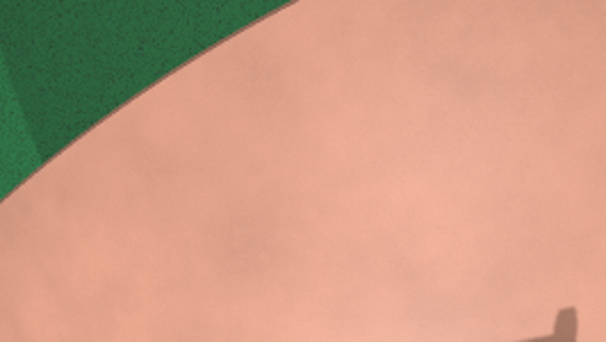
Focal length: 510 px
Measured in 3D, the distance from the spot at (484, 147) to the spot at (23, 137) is 143.5 cm.
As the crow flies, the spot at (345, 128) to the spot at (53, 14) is 133 cm.
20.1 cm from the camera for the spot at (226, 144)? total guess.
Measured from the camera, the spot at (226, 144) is 18.5 cm away.
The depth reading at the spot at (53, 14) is 123.4 cm.
